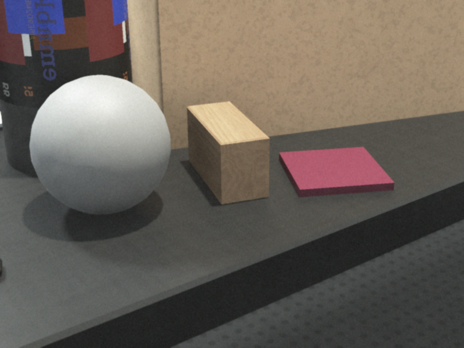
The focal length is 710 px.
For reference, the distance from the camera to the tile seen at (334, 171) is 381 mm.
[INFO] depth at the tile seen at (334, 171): 381 mm
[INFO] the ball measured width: 64 mm
